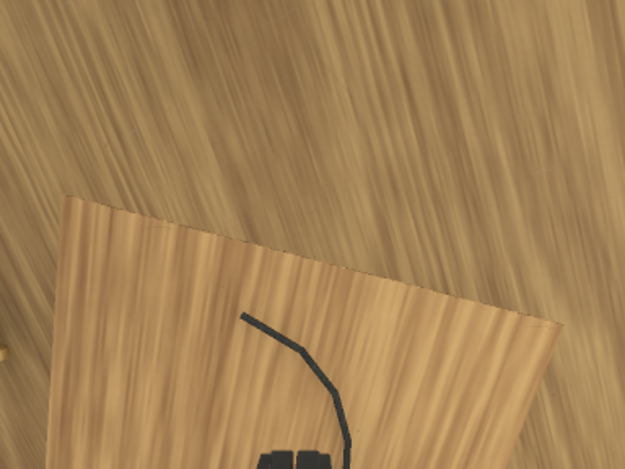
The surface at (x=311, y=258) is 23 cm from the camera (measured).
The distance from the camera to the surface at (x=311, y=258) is 23 cm.
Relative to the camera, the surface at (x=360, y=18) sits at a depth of 21 cm.
